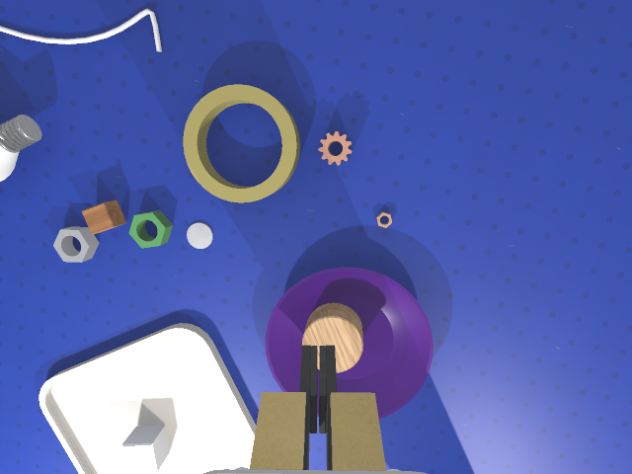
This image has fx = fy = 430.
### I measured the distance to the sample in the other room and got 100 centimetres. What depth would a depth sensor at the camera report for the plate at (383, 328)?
Approximately 41.3 centimetres.

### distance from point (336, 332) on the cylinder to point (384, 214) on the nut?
Roughly 11.5 centimetres in a straight line.

